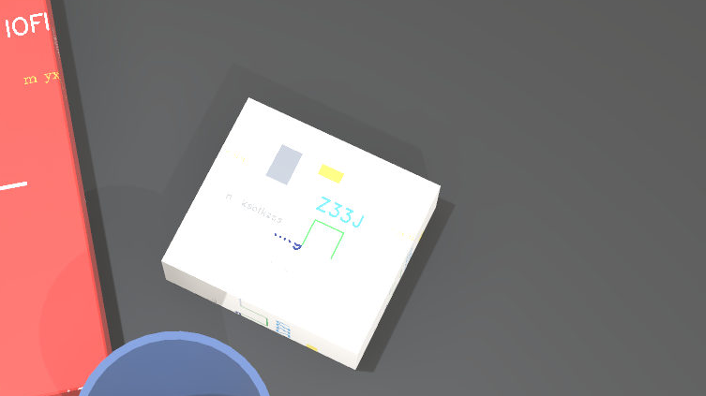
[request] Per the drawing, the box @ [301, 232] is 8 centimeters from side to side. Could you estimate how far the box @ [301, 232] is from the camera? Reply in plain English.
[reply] The camera is 69.3 centimeters from the box @ [301, 232].
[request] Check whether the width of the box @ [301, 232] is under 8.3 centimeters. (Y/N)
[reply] Y
